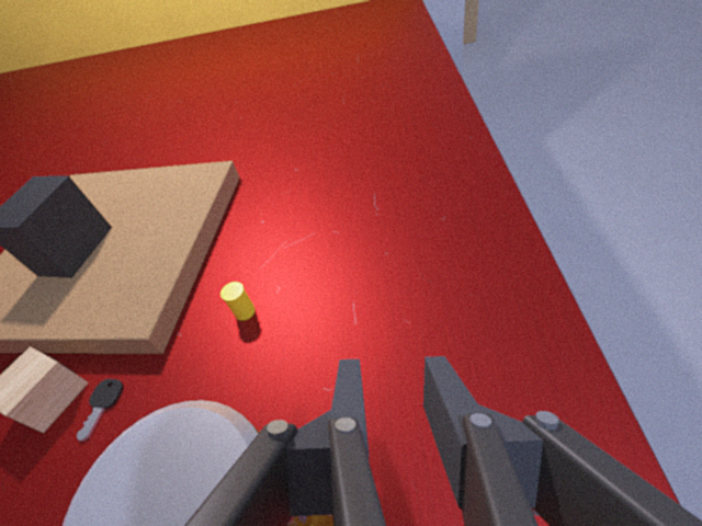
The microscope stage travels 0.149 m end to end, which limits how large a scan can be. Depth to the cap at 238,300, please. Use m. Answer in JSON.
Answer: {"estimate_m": 0.295}
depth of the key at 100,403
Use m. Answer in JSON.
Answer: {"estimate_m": 0.28}
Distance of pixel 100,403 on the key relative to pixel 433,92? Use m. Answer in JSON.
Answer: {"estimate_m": 0.475}
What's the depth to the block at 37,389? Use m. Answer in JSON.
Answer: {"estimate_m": 0.265}
